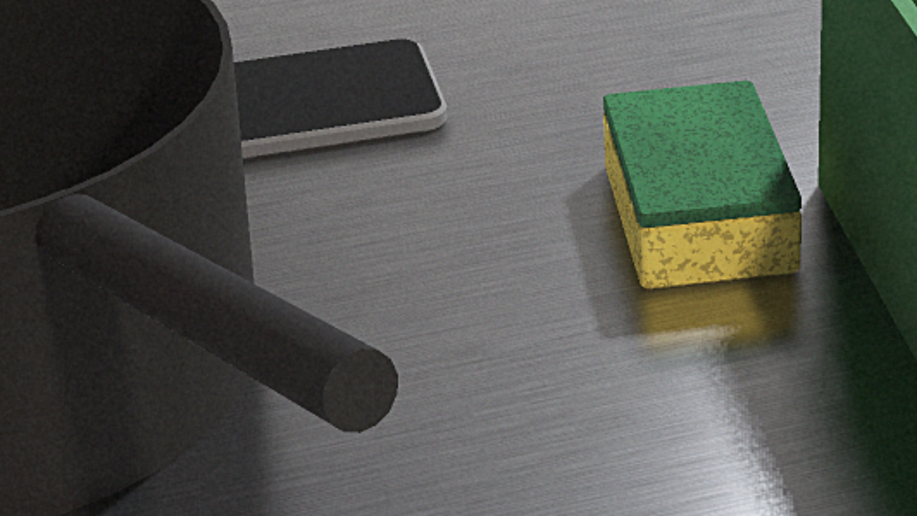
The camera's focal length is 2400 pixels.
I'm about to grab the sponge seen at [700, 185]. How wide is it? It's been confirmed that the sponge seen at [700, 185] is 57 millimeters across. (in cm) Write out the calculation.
Real size = 5.7 cm (from the question)
Answer: 5.7 cm
